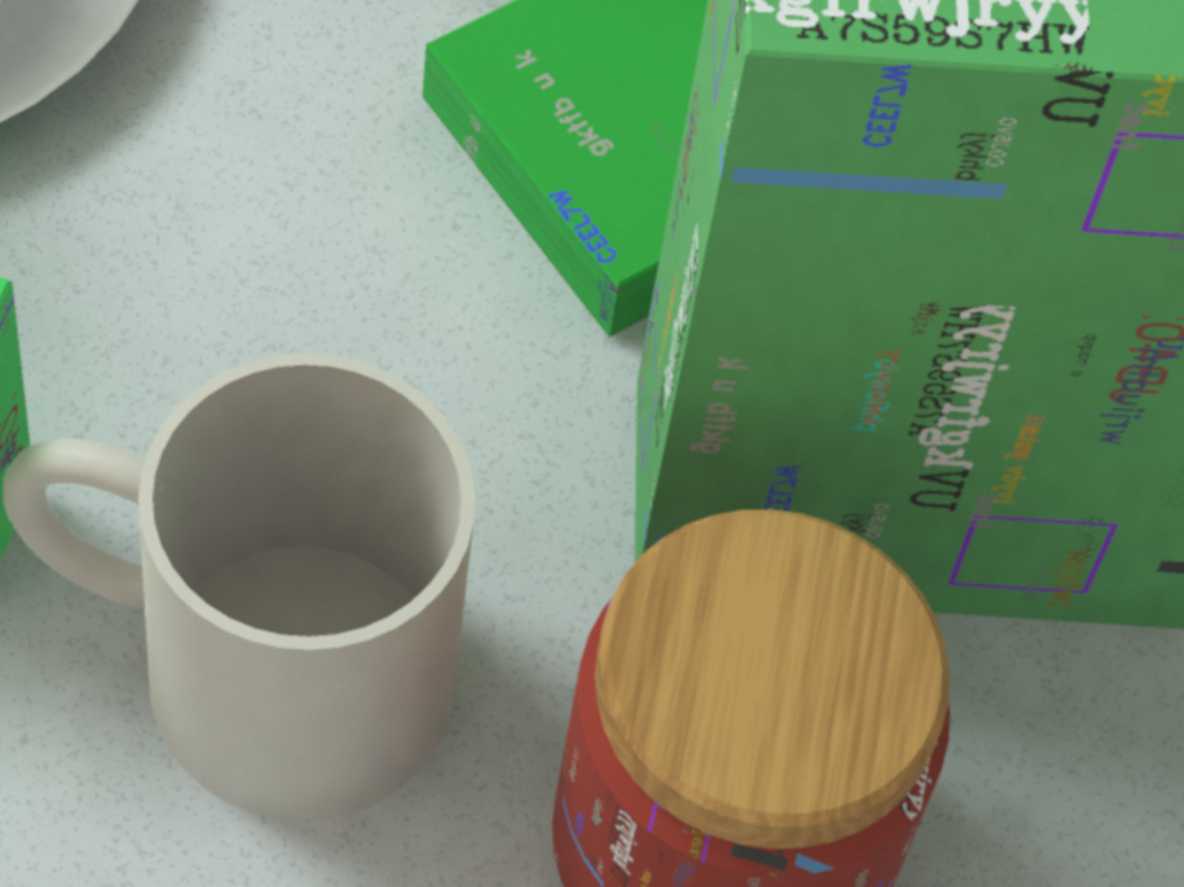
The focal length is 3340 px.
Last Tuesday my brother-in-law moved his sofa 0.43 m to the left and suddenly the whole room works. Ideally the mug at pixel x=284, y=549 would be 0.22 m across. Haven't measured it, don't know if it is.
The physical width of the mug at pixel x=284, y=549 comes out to 0.09 m.
